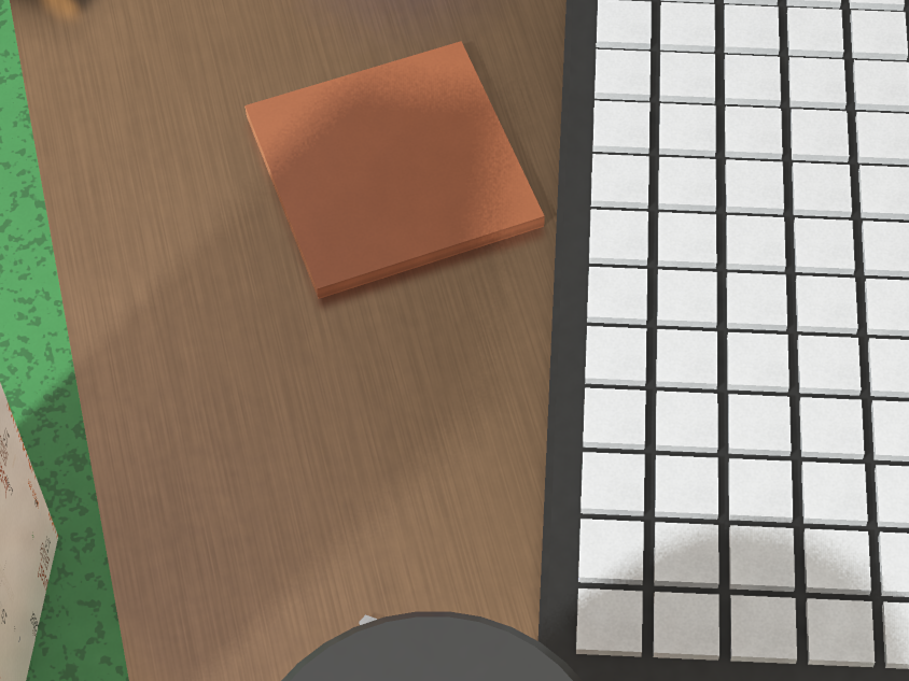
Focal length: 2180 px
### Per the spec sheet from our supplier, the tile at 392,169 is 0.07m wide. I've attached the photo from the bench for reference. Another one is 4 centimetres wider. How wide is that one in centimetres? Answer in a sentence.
That would be 11 centimetres.

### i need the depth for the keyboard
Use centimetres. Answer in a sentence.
The camera is 62.5 centimetres from the keyboard.

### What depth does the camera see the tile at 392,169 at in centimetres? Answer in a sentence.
It's 64.2 centimetres away.

